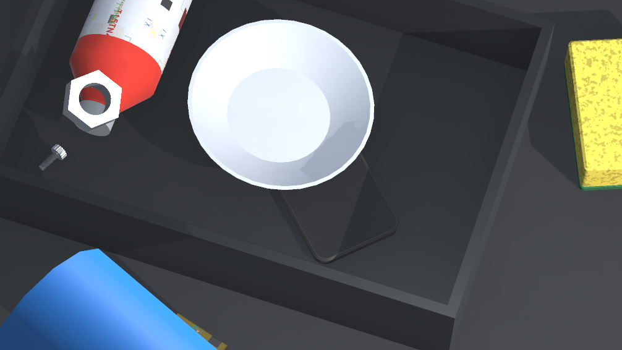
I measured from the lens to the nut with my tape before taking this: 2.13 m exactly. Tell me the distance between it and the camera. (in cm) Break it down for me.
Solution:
Depth ≈ 213.0 cm (given)
There's nothing to calculate: the depth is 213.0 cm.
